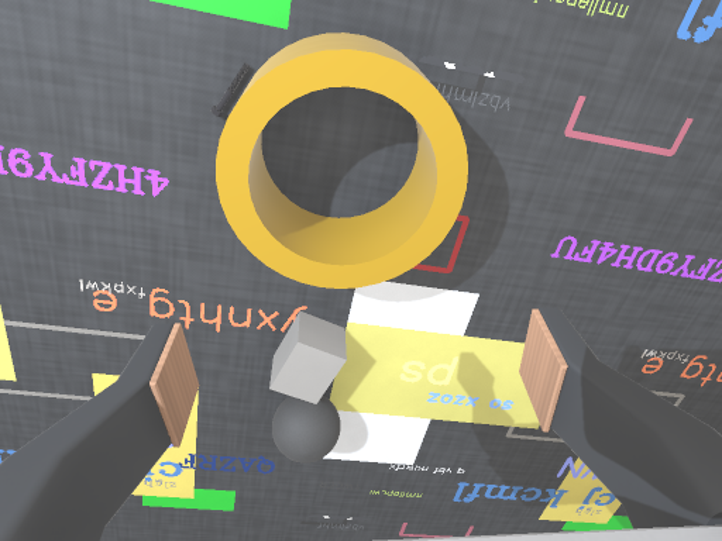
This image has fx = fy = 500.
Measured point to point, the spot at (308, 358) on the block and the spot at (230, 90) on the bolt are 142 mm apart.
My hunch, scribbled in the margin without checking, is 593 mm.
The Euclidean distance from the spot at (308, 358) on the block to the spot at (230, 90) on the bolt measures 142 mm.
